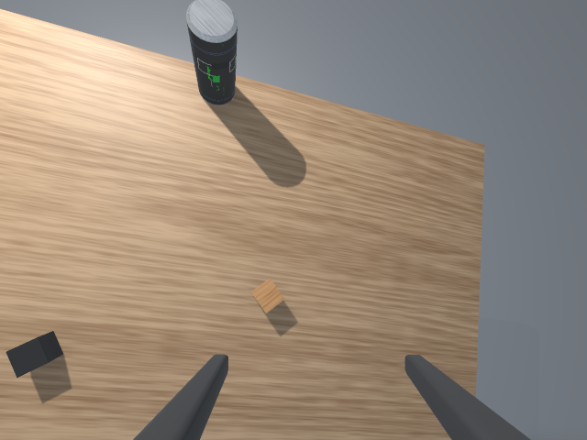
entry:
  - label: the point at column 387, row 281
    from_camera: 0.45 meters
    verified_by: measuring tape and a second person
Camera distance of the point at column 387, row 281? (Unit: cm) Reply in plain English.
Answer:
The camera is separated from the point at column 387, row 281 by 45 cm.
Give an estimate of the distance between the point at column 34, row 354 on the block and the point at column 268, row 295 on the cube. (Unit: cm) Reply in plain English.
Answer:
The direct distance between the point at column 34, row 354 on the block and the point at column 268, row 295 on the cube works out to 26.5 cm.
